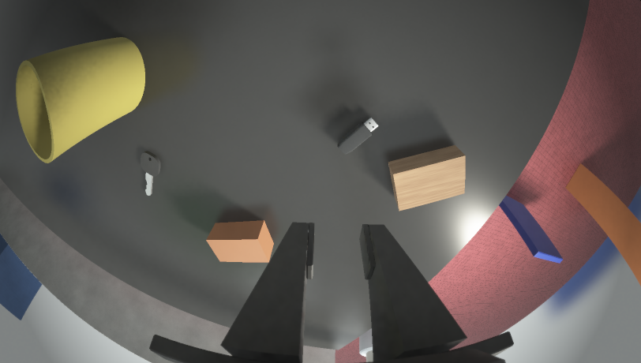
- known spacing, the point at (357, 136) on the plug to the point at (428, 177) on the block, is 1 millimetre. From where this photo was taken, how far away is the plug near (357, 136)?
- The plug near (357, 136) sits about 155 millimetres away.
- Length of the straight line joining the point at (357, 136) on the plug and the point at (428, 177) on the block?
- Roughly 60 millimetres. The 1 millimetre figure must have the wrong number or unit.
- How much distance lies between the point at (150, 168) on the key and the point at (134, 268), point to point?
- Just about 277 millimetres.
